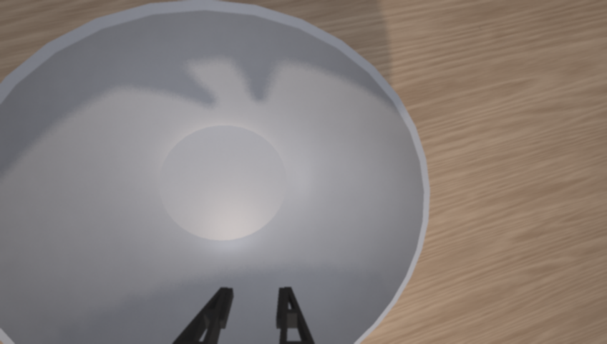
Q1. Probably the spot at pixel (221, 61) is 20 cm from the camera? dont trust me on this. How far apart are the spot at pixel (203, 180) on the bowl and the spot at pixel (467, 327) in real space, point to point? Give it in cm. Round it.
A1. 27

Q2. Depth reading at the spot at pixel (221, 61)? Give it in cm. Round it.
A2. 15

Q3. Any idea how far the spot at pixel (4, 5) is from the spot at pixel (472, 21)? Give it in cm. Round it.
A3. 24

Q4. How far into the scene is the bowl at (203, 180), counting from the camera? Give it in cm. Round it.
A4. 19

